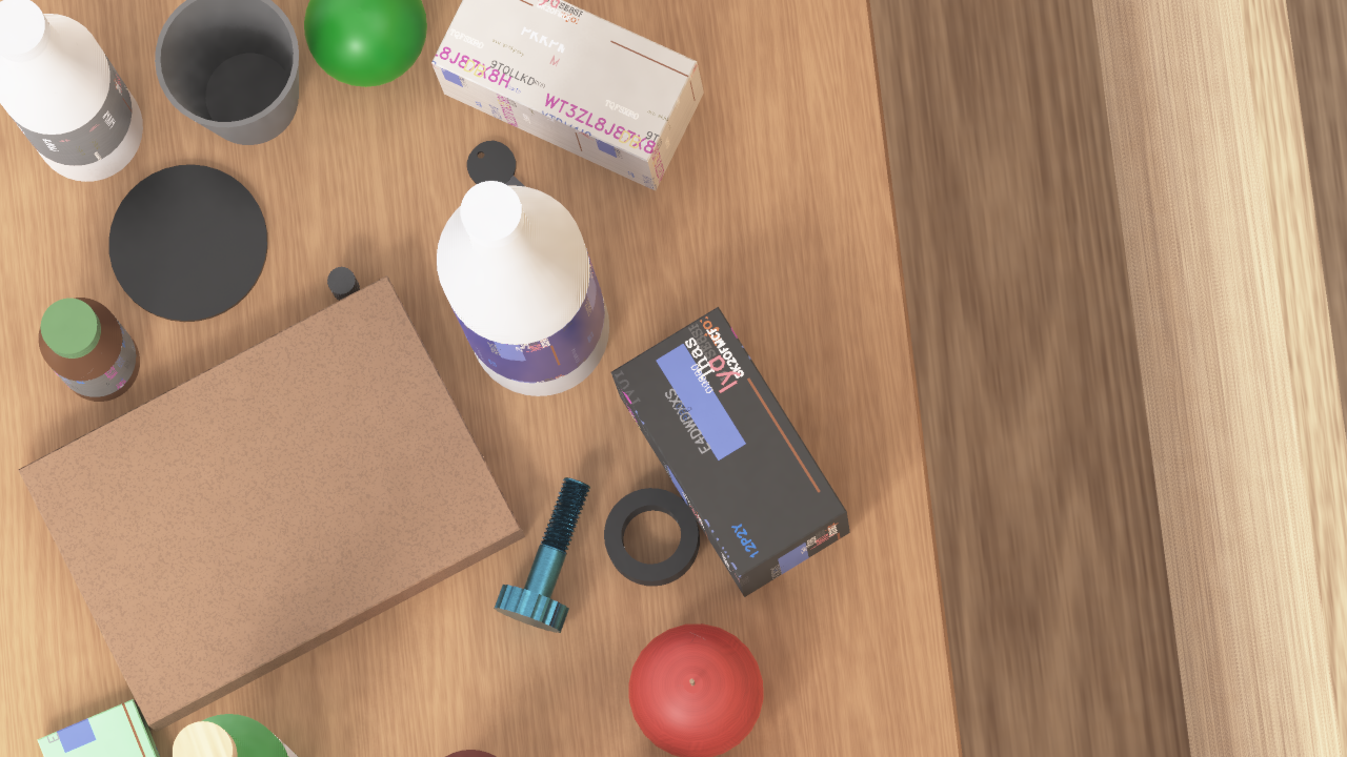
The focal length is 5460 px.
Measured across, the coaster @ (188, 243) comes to 0.09 m.
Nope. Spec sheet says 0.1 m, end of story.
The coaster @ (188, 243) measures 0.1 m across.
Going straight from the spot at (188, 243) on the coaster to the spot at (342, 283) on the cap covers 0.11 m.
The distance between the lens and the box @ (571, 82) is 3.38 m.
